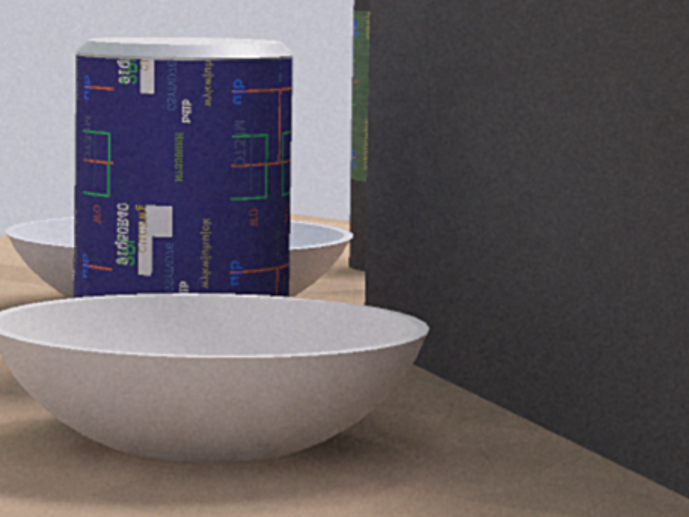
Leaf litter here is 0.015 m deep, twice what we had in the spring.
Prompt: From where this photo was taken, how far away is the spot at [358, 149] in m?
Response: ~1.16 m

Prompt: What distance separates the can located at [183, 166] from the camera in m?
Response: ~0.854 m

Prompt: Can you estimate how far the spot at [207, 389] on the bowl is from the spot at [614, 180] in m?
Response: ~0.132 m

